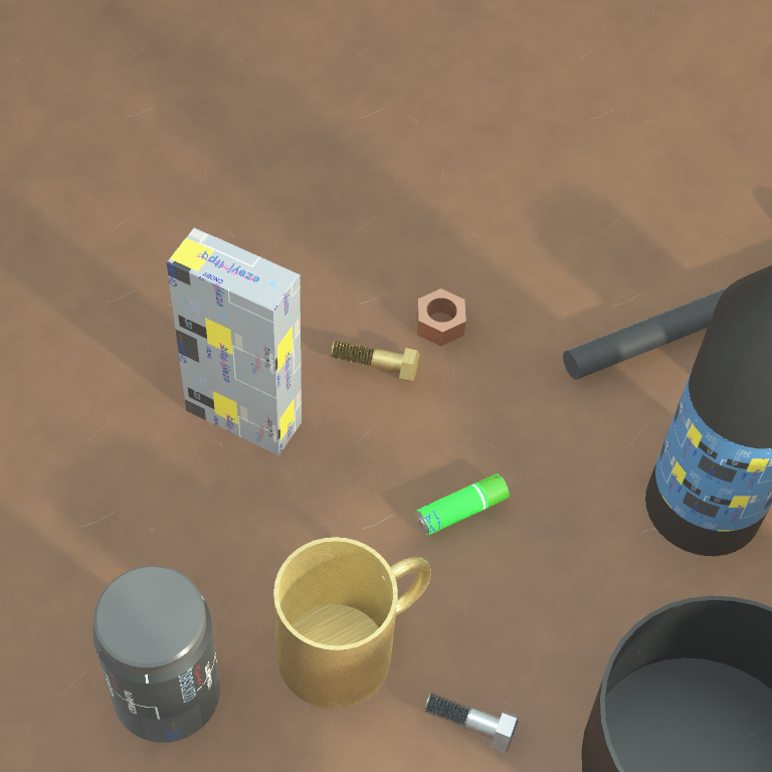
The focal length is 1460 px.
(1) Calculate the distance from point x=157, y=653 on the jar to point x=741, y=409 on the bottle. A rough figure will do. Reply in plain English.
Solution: ~40 cm
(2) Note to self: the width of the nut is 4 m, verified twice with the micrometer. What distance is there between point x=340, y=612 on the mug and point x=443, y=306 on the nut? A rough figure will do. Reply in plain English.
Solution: ~29 cm
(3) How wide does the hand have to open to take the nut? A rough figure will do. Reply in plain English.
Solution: It looks closer to 4 cm, so I'd double-check that 4 m.
